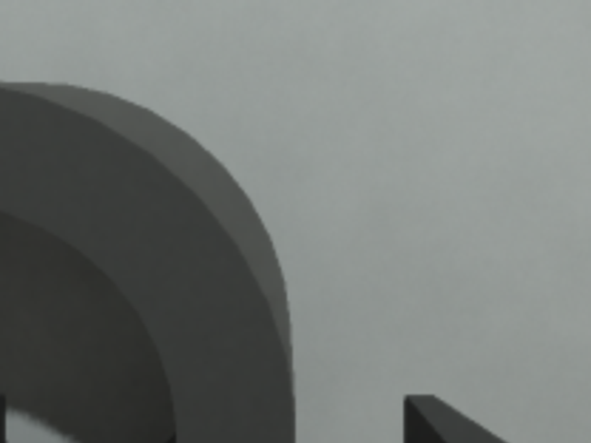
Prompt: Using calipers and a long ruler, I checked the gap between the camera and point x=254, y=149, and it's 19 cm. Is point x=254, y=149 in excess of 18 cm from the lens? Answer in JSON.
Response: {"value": true}

